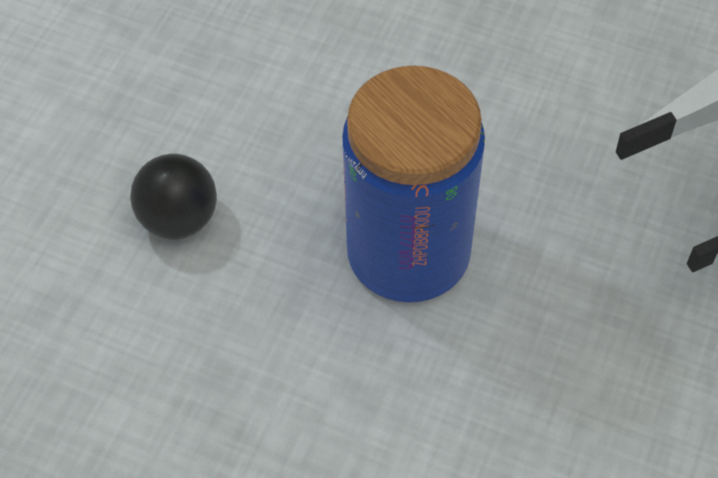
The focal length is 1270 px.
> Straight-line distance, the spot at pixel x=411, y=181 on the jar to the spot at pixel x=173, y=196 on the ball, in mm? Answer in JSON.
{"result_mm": 182}
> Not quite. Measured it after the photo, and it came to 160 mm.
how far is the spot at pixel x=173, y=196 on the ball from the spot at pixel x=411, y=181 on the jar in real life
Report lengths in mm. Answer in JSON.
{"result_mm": 160}
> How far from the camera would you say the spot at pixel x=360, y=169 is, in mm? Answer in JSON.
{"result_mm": 634}
